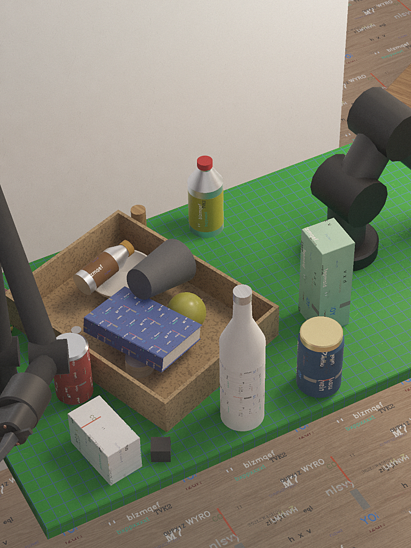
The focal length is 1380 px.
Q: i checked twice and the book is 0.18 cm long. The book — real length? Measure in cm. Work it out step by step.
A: 0.18 cm can't be right, so I'll go by the picture.
Distance from the camera ≈ 245.3 cm
Endpoints: (97, 306), (186, 351)
Size in pixels = √((186 - 97)² + (351 - 306)²) = 100 px
Real size = distance from the camera × size in pixels / focal length = 245.3 × 100 / 1380 = 17.8 cm
